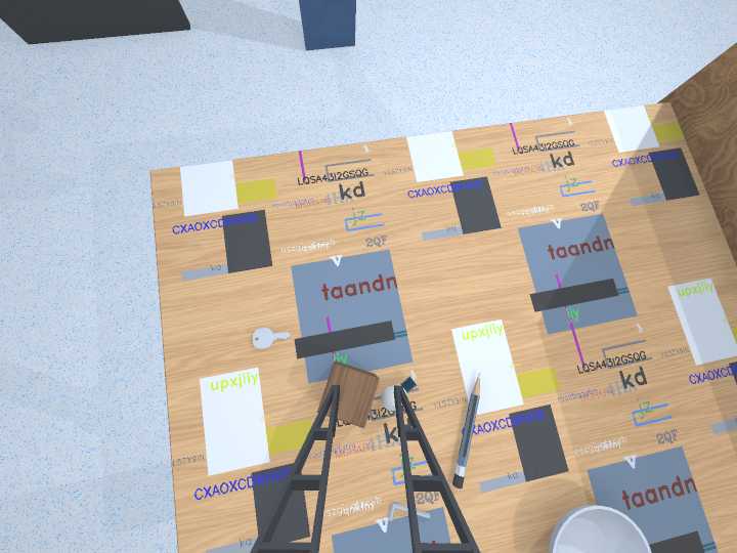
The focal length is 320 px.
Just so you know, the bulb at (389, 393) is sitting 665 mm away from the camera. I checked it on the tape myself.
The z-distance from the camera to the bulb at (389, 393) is 665 mm.
